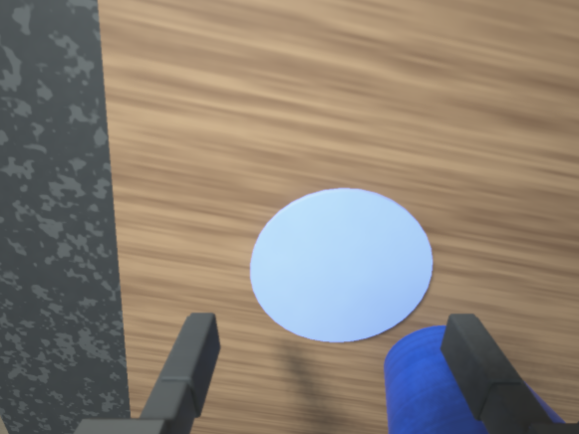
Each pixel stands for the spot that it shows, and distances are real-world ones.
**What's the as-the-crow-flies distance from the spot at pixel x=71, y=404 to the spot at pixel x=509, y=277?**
29.4 cm.

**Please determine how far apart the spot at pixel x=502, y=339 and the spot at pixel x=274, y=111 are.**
18.3 cm.

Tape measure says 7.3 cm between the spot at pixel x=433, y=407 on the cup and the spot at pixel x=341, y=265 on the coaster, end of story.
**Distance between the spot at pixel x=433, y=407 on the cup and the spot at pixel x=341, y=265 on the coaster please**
7.3 cm.

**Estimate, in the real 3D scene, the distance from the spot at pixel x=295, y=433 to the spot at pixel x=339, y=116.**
22.1 cm.

